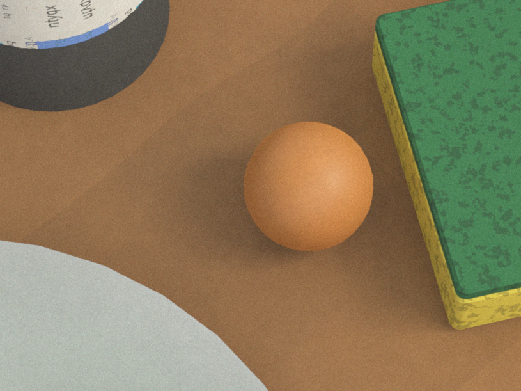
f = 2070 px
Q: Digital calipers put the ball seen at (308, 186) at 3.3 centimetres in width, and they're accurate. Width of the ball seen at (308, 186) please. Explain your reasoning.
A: Actual span ≈ 3.3 cm (from the question)
Answer: 3.3 cm
